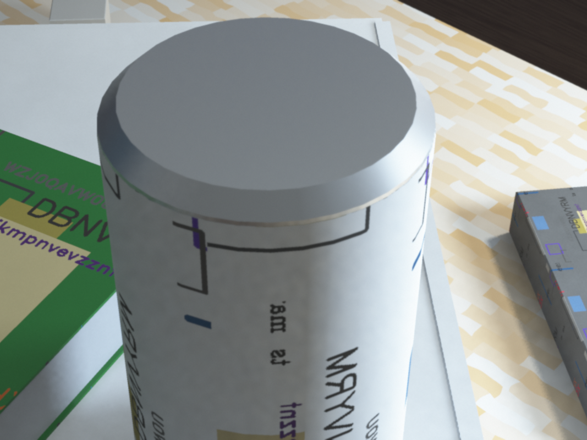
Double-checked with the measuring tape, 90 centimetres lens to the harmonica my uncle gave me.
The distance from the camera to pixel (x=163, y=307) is 22.8 centimetres.
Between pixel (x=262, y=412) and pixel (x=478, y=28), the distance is 236.3 centimetres.
